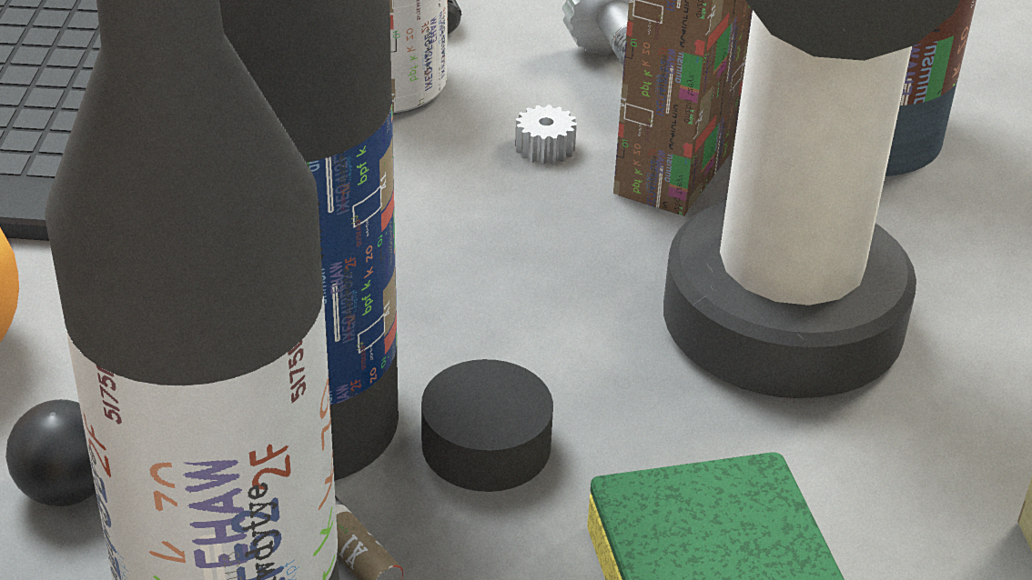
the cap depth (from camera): 624 millimetres.
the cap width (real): 49 millimetres.
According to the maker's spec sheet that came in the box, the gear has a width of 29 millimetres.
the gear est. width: 29 millimetres.
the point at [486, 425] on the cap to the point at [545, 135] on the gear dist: 208 millimetres.
